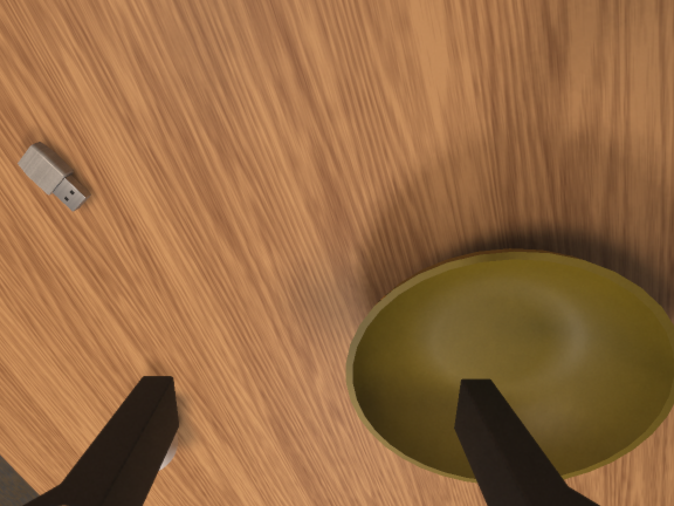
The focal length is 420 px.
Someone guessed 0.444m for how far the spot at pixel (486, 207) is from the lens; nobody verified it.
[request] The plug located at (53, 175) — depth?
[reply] about 0.185m
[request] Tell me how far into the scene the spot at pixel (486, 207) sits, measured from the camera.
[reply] about 0.171m
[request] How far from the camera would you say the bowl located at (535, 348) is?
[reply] about 0.195m
